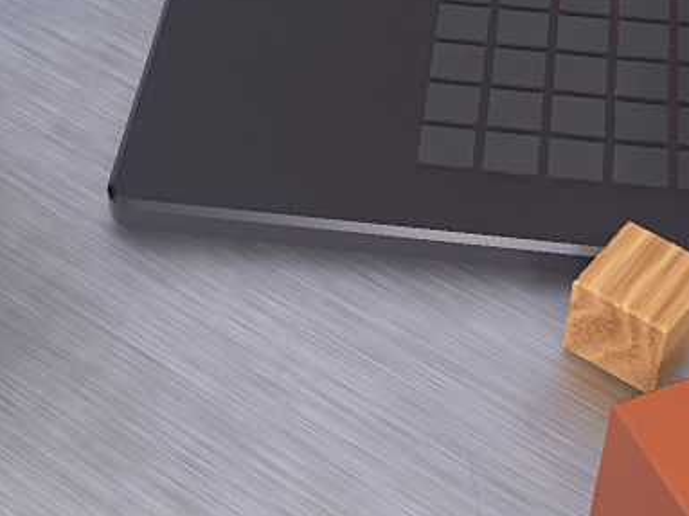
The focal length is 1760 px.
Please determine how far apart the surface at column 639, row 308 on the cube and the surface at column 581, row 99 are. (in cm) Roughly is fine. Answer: A straight line from the surface at column 639, row 308 on the cube to the surface at column 581, row 99 would be 10 centimetres long.
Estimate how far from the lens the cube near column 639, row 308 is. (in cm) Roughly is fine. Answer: The depth at the cube near column 639, row 308 is 45 centimetres.
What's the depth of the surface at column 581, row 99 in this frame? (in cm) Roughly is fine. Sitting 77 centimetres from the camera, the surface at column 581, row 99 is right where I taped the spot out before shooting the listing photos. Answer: Measured from the camera, the surface at column 581, row 99 is 77 centimetres away.
